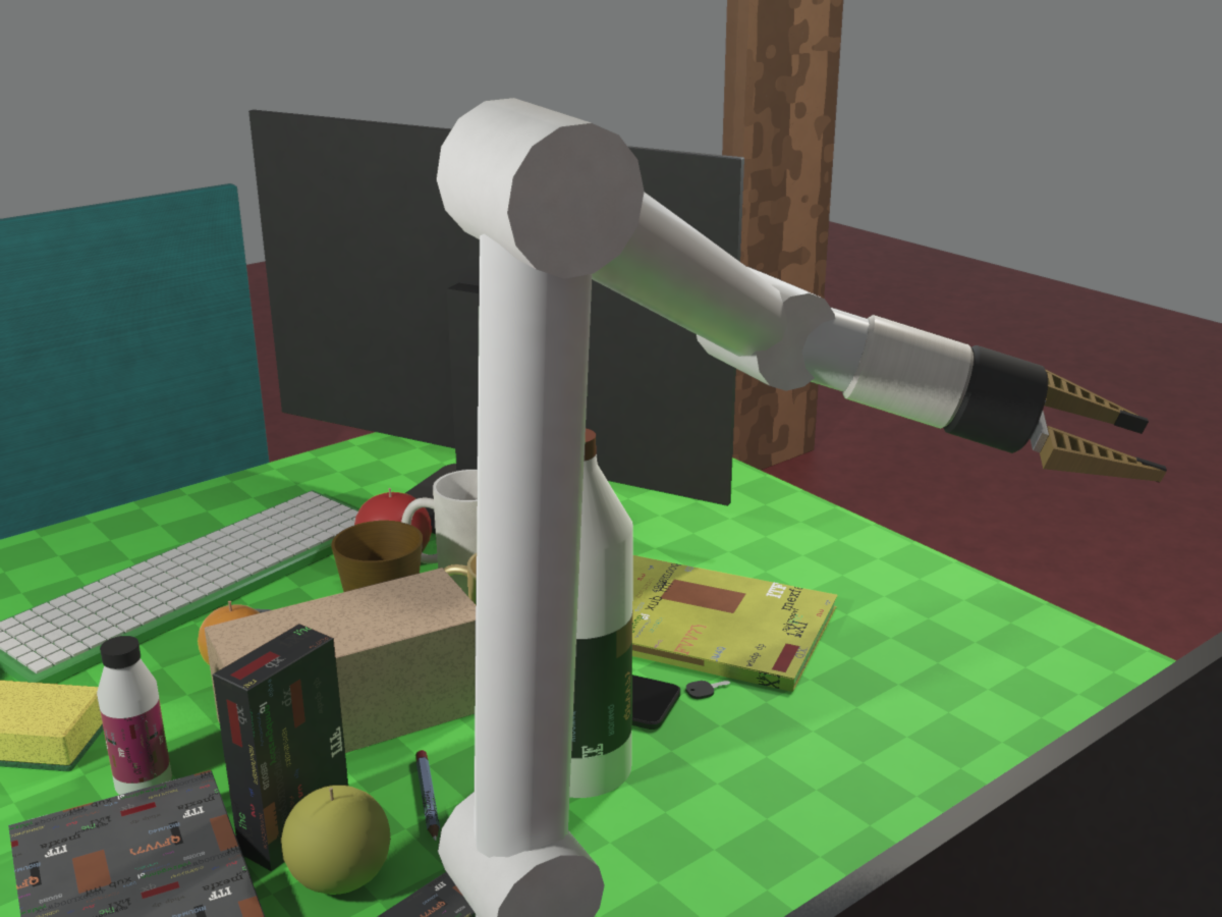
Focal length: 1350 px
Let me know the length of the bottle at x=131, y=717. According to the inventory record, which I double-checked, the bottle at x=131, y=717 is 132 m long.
132 m can't be right. It looks like about 132mm.
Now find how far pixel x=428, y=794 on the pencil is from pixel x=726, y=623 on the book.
about 374mm
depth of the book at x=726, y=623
about 1355mm
